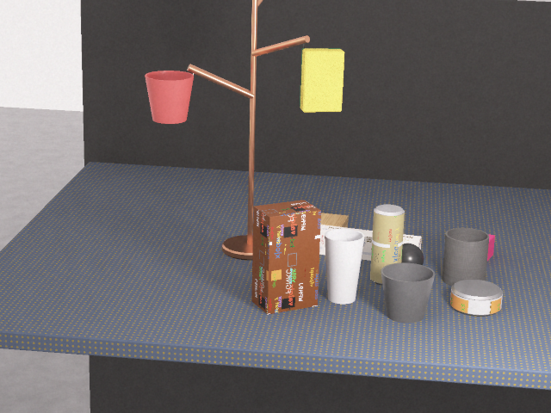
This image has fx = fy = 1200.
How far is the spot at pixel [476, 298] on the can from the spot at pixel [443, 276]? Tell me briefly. It comes to 0.5 ft.
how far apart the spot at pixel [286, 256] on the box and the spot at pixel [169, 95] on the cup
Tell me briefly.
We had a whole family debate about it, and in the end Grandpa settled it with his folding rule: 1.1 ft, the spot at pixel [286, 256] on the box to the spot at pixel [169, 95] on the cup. From what you told me, 1.1 ft.
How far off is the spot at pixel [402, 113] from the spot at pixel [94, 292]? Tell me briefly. 2.8 ft
